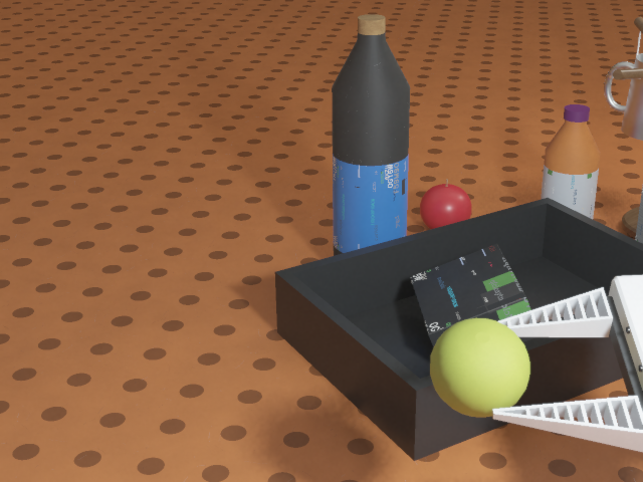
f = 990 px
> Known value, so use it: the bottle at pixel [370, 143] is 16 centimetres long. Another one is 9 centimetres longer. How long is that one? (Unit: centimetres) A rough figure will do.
25
